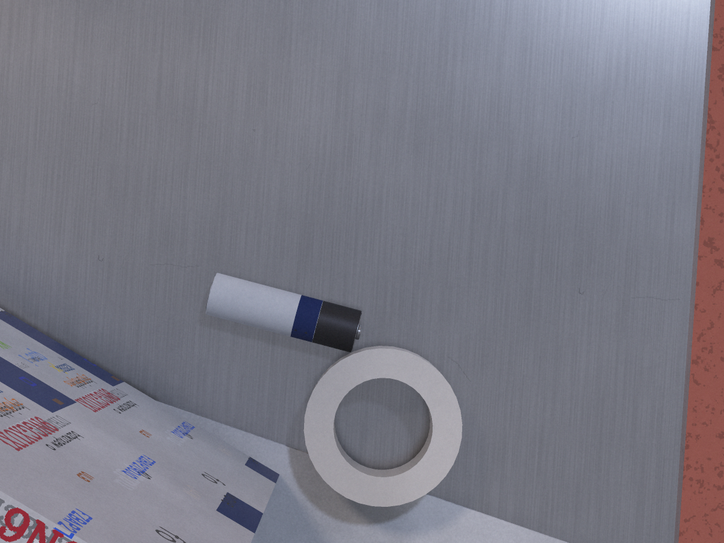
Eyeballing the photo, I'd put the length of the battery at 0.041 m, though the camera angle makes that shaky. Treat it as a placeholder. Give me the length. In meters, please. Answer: 0.051
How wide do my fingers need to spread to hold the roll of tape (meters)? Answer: 0.051
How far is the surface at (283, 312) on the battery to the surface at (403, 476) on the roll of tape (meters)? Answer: 0.066
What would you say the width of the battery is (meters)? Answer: 0.014
